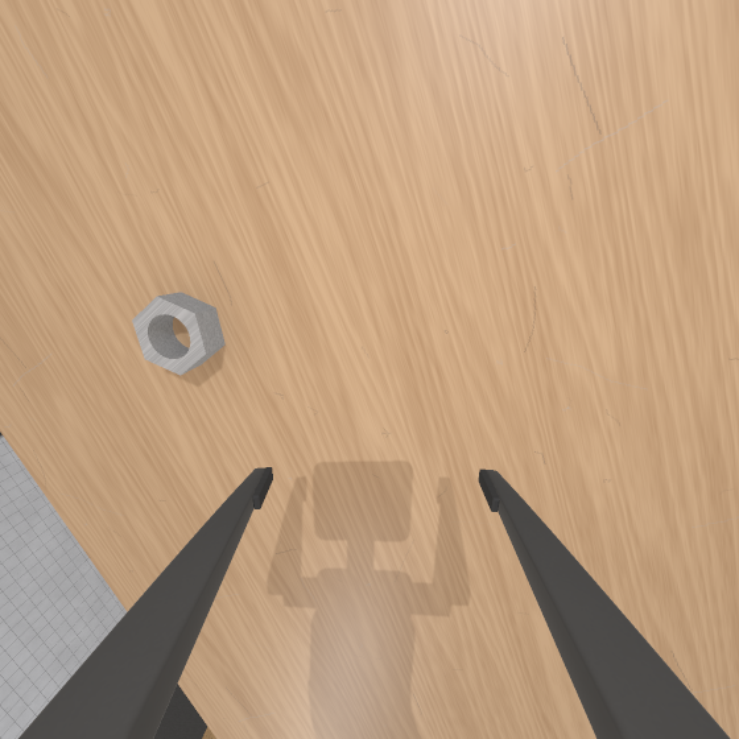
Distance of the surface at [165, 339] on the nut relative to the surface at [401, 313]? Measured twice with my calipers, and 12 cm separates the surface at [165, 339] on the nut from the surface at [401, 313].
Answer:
12 cm
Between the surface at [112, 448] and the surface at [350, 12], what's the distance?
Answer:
Approx. 25.1 cm
